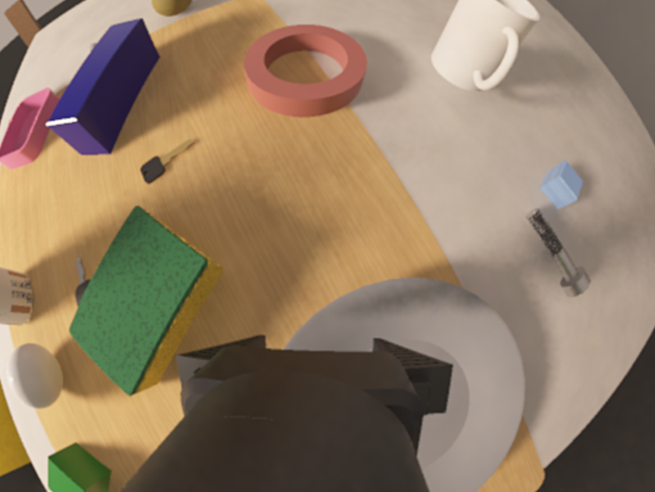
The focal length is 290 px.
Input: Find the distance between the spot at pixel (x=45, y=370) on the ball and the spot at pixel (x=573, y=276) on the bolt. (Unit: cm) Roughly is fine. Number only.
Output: 46
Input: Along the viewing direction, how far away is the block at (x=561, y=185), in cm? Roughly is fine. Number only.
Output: 21
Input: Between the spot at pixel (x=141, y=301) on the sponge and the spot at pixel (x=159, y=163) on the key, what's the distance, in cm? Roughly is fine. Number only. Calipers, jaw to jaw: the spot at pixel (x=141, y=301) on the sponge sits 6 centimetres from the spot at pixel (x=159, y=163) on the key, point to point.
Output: 6
